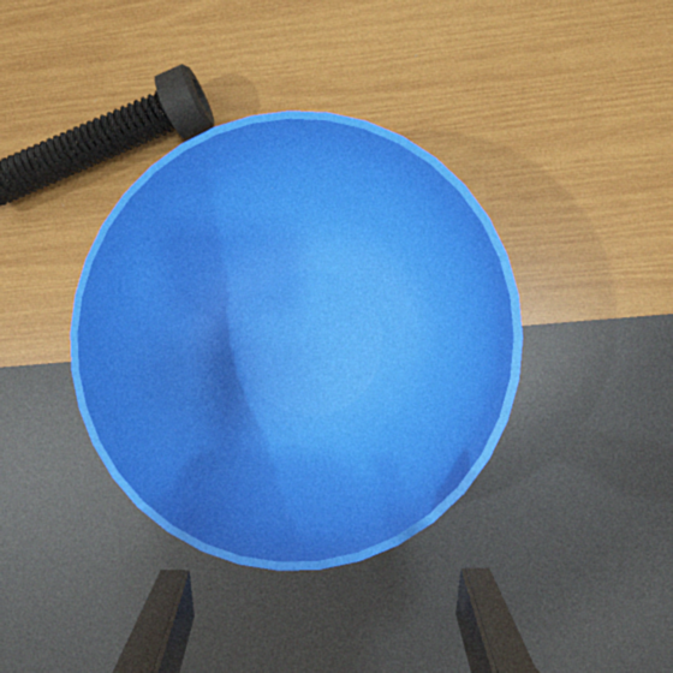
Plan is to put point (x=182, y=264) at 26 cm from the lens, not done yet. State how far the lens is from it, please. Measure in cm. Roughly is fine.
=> 25
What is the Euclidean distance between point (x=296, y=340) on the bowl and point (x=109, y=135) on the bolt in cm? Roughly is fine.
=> 13
